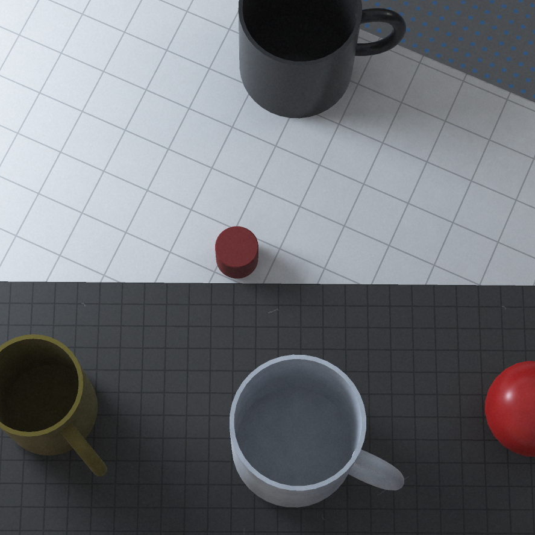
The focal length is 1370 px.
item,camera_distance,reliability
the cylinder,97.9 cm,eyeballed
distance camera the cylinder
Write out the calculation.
True size ≈ 3.2 cm
Edges: (215, 252), (258, 252)
Apparent size = 258 − 215 = 43 px
Distance from the camera = focal length × true size / apparent size = 1370 × 3.2 / 43 = 102.0 cm
